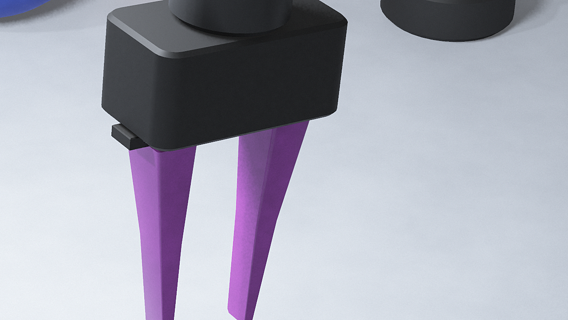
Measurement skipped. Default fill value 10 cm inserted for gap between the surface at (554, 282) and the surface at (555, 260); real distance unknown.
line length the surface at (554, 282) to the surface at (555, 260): 2 cm
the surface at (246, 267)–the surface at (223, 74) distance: 12 cm
